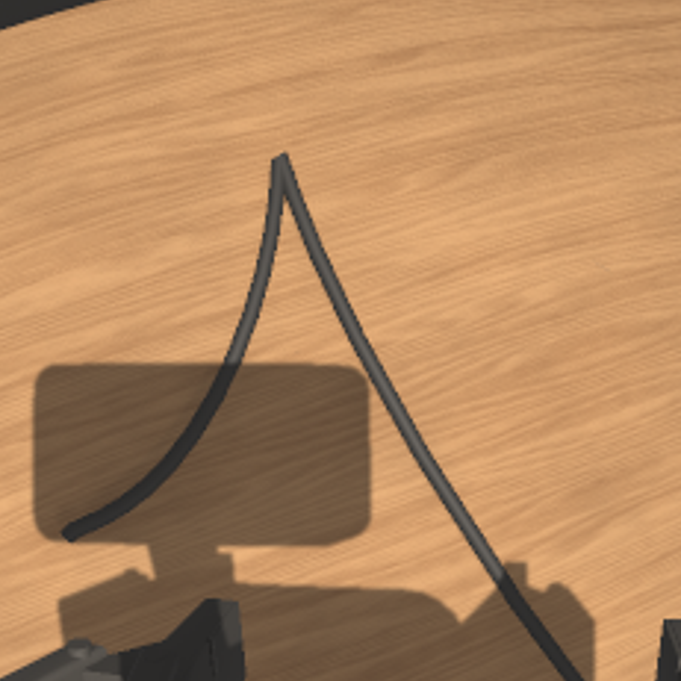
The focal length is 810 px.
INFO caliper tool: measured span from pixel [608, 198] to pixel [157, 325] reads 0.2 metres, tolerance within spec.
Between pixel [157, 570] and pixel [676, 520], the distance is 0.213 metres.
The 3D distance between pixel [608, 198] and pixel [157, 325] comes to 0.2 metres.
